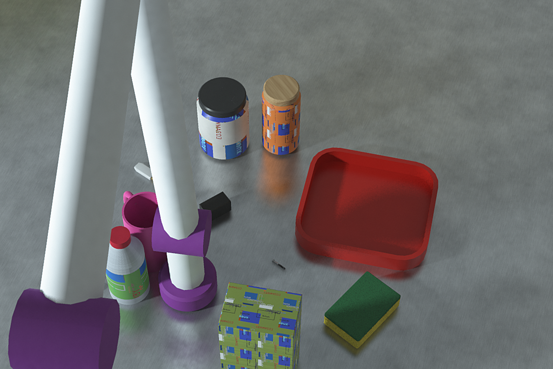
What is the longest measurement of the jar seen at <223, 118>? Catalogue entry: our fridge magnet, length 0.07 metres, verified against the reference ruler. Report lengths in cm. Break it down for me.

Depth ≈ 170.4 cm
Edge pixels: (222, 77), (224, 159)
Size in pixels = √((224 − 222)² + (159 − 77)²) = 82 px
Focal length ≈ 1080 px
Physical size = depth × size in pixels ÷ focal length = 170.4 × 82 ÷ 1080 = 12.9 cm
